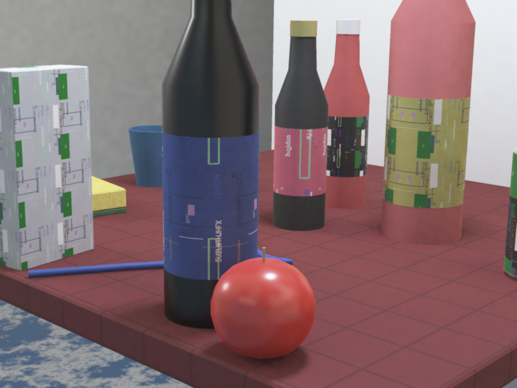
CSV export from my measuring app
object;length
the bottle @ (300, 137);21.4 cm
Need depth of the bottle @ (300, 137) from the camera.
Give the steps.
Physical span ≈ 21.4 cm (from the question)
Endpoints: (298, 230), (303, 20)
Apparent span = √((303 - 298)² + (230 - 20)²) = 210 px
Focal length ≈ 840 px
Distance = focal length × physical span / apparent span = 840 × 21.4 / 210 = 85.6 cm
